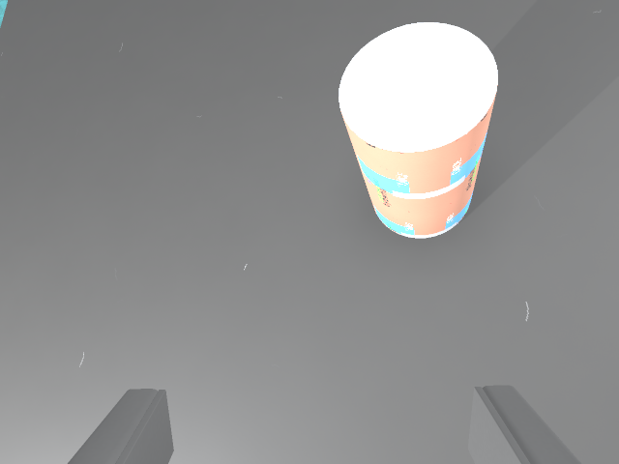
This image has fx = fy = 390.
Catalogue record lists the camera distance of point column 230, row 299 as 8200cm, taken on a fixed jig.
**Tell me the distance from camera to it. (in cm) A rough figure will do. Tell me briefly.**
That 8200cm doesn't fit this picture. I'd estimate 29cm.

